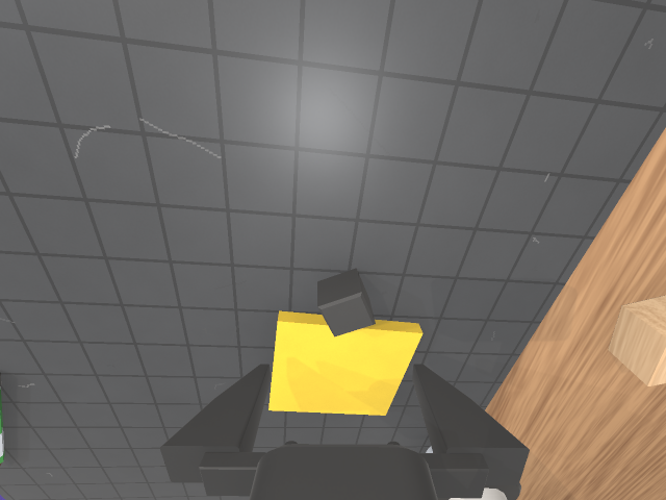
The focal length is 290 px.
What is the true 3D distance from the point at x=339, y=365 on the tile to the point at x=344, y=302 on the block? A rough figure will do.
6 centimetres
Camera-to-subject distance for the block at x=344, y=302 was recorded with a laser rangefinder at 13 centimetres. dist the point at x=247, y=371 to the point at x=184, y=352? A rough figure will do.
4 centimetres
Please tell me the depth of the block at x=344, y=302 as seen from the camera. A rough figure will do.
13 centimetres
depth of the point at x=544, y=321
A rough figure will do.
18 centimetres
